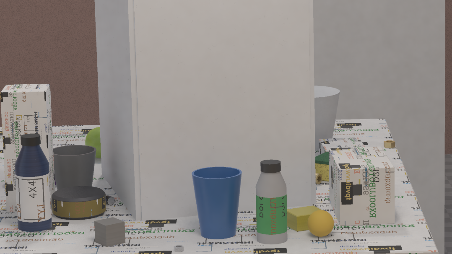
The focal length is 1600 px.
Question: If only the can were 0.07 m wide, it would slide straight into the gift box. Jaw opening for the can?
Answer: 0.08 m.

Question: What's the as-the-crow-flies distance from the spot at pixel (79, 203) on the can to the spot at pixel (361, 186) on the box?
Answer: 0.44 m.

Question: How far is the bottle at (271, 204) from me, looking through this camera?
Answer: 2.35 m.

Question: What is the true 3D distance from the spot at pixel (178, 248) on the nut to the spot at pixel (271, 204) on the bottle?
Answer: 0.15 m.

